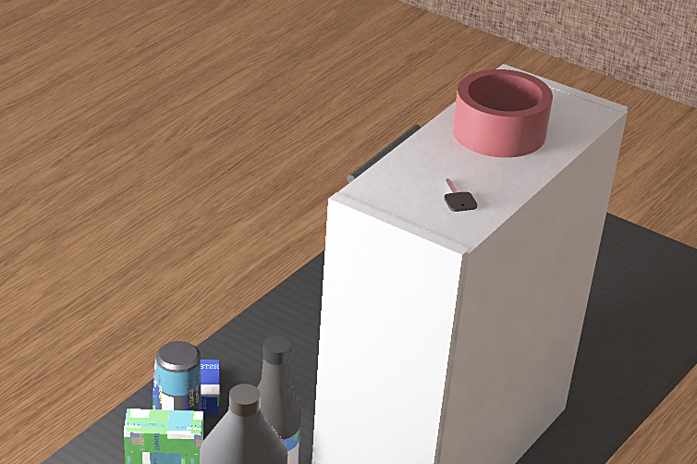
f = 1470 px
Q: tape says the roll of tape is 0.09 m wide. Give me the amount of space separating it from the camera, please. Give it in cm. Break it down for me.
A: Real span: about 9.0 cm (as stated)
Endpoints: (456, 106), (548, 120)
Span in pixels = sqrt((548 - 456)^2 + (120 - 106)^2) = 93 px
Depth = focal length * real span / span in pixels = 1470 * 9.0 / 93 = 142.3 cm
